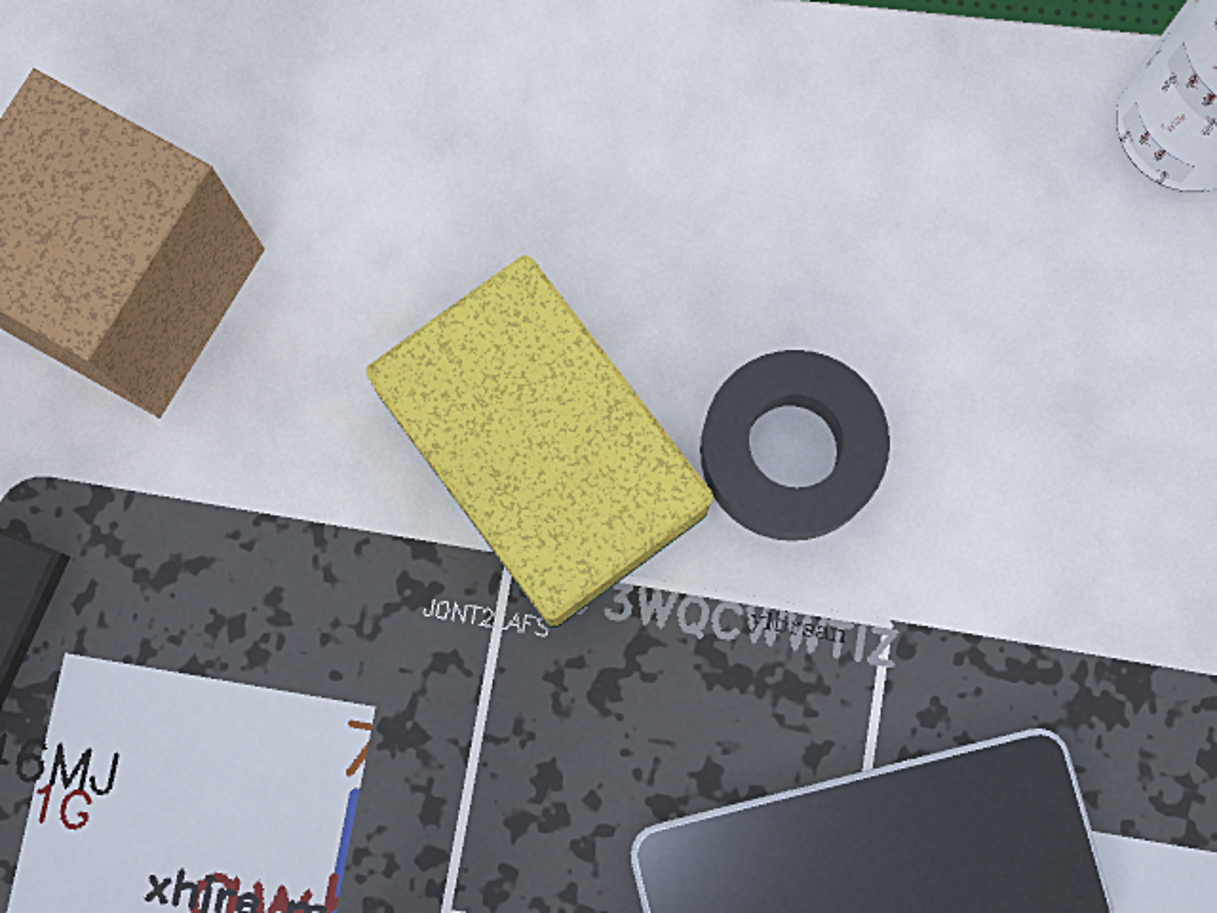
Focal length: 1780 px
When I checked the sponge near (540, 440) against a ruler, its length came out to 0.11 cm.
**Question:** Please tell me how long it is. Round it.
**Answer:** That 0.11 cm doesn't fit this picture. I'd estimate 0.11 m.

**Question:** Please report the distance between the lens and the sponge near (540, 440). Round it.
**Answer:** 0.58 m

